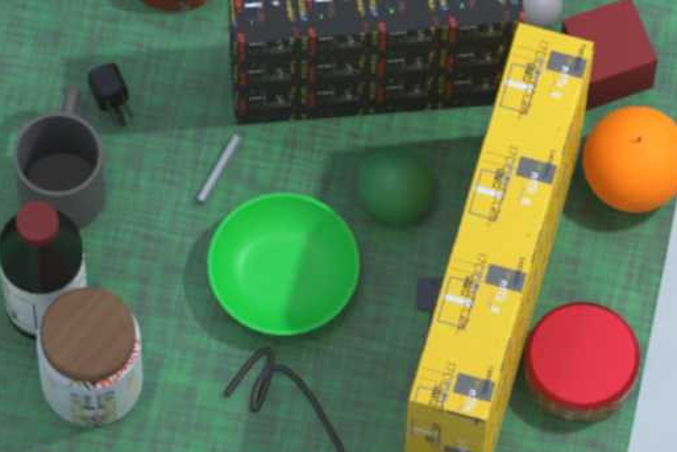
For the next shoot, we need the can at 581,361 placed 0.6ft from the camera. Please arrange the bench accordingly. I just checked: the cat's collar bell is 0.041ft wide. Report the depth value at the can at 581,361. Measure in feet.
12.7ft
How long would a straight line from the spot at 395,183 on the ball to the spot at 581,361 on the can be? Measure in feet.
0.6ft
